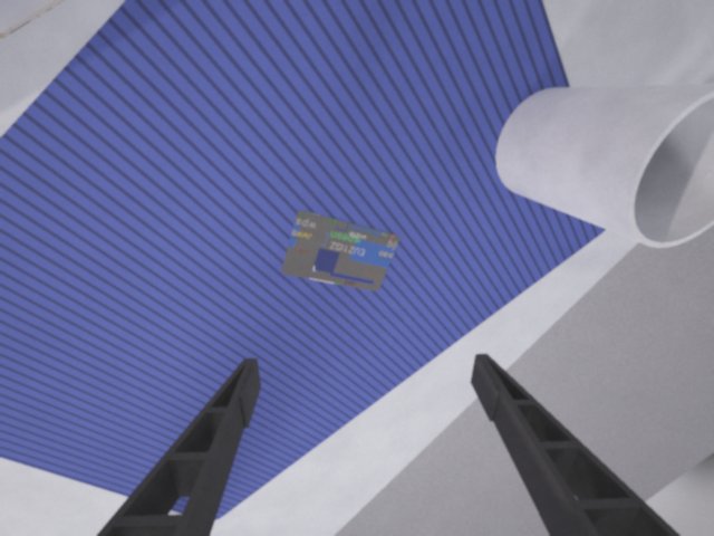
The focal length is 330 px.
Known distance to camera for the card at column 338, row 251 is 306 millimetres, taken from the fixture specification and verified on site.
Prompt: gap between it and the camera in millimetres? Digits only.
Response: 306

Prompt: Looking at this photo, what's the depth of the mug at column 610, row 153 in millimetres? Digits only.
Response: 196

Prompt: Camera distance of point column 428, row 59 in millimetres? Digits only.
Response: 251

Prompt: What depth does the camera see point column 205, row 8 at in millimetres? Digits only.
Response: 208

